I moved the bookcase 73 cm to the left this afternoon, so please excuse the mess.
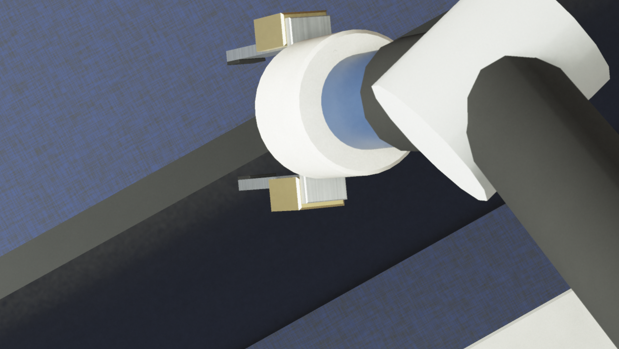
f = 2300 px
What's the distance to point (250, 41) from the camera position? That's 225 cm.
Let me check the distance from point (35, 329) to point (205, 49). I'd say 90 cm.
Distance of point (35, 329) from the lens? Approximately 138 cm.
